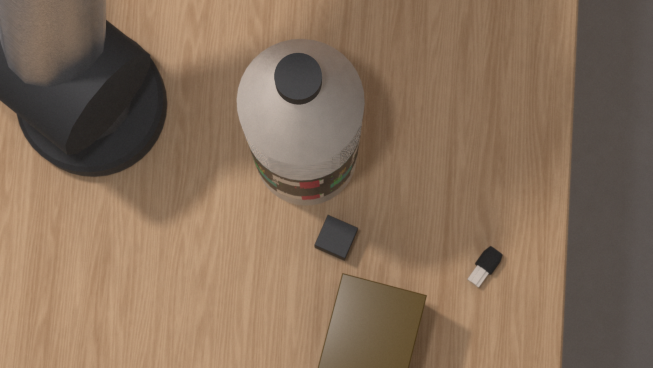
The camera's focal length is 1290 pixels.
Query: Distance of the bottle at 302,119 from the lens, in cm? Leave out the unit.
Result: 83.8
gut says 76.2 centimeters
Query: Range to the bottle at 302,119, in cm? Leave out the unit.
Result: 83.8
